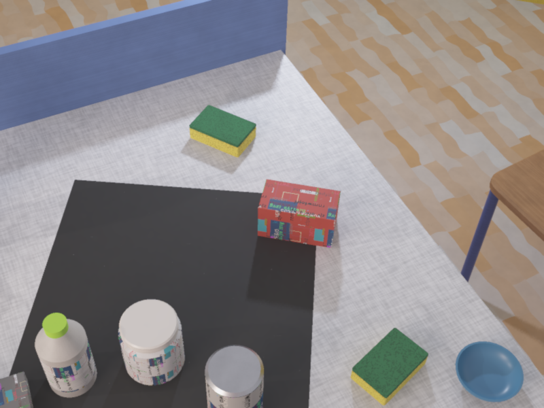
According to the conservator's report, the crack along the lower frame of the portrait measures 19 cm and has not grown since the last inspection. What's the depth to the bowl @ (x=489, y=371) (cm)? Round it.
109 cm
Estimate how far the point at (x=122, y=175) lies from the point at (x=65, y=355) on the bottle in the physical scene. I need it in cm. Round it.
43 cm
